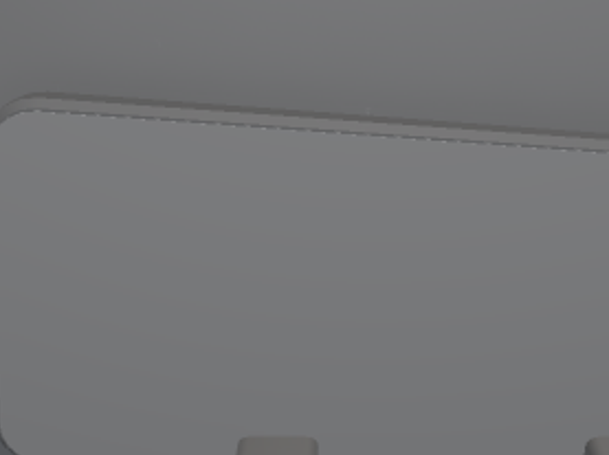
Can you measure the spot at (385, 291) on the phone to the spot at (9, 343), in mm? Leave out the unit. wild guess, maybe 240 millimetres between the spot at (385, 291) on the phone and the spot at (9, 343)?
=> 70
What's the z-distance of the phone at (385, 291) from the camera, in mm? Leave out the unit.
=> 153
